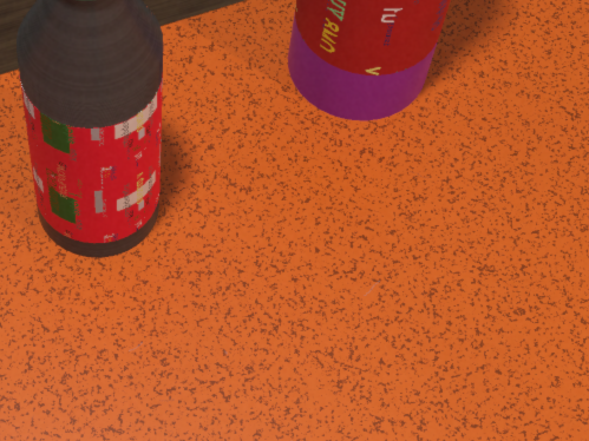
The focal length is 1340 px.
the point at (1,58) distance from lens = 162cm
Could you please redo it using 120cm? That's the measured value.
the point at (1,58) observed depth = 120cm
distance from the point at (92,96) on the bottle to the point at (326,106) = 15cm
